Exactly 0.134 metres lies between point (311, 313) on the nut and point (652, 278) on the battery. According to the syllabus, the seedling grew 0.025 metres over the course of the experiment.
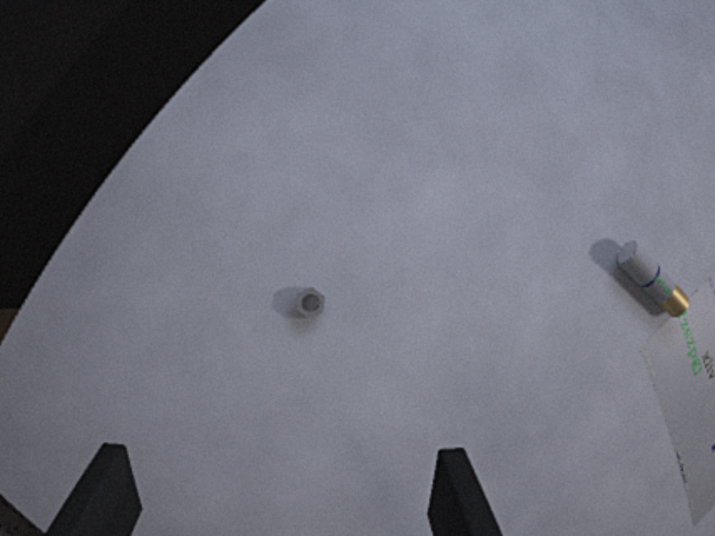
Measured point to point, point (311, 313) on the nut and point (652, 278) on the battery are 0.134 metres apart.
